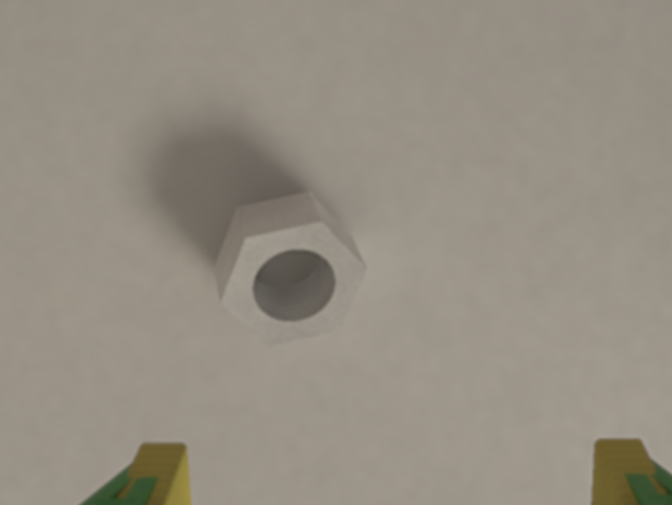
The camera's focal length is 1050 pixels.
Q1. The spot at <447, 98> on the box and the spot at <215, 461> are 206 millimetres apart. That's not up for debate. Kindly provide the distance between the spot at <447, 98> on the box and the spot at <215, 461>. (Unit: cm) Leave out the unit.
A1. 20.6

